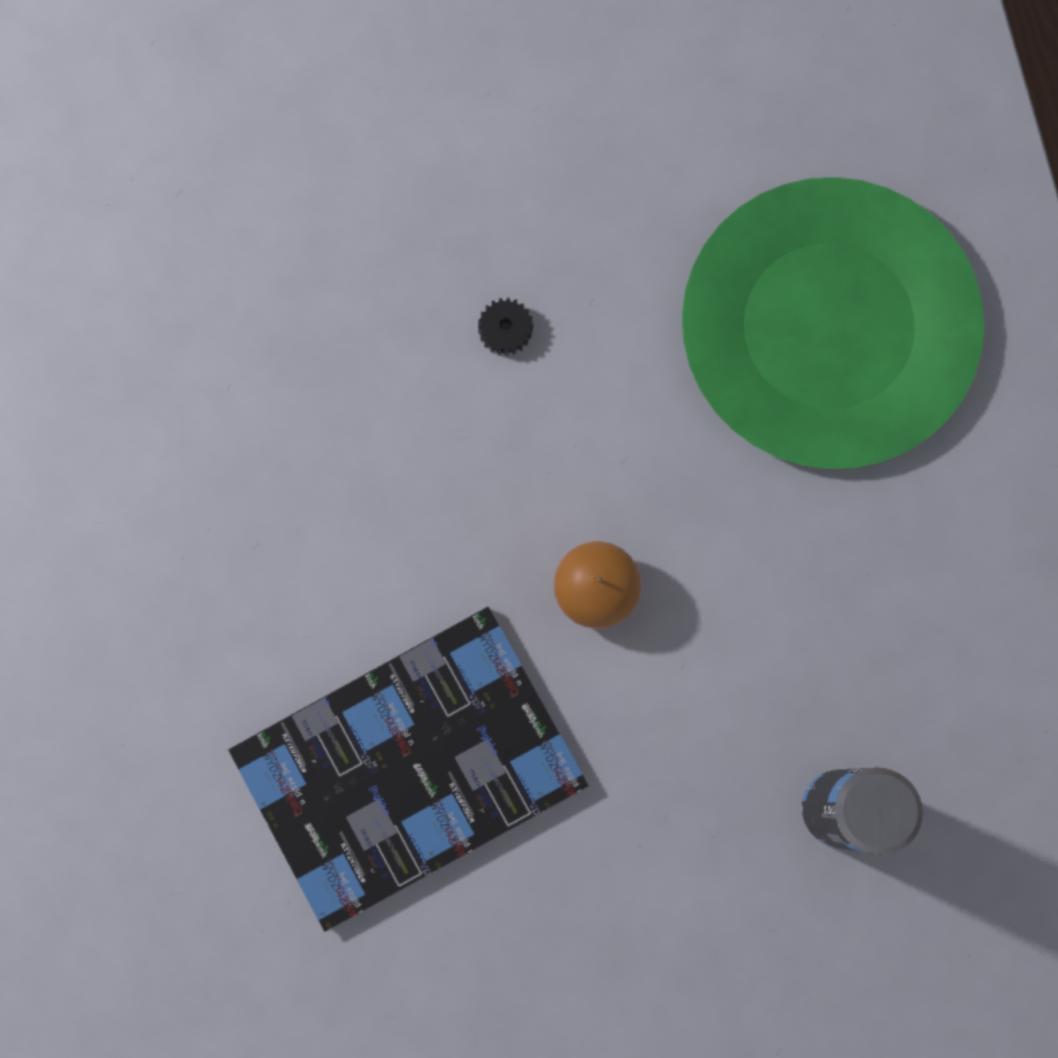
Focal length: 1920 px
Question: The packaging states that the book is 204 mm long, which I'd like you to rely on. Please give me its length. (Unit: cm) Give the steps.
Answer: Real size ≈ 20.4 cm (as stated)
There's nothing to calculate: the length is 20.4 cm.
